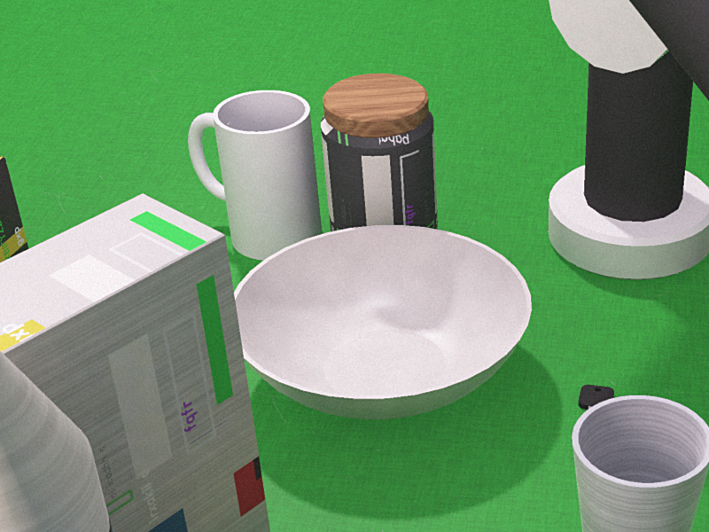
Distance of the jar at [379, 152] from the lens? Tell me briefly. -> 89.4 centimeters from the camera.
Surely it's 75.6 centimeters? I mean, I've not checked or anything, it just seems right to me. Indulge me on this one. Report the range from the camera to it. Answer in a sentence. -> The jar at [379, 152] sits about 89.4 centimeters away.
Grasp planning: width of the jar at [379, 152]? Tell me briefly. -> Probably around 7.5 centimeters.
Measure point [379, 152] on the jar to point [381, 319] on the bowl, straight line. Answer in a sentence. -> They're about 11.1 centimeters apart.
